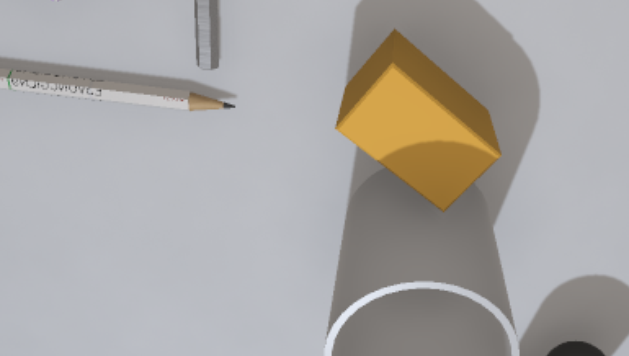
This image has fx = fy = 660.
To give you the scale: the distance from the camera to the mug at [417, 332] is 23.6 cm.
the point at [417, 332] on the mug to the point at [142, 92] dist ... 12.6 cm.
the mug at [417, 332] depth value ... 23.6 cm.
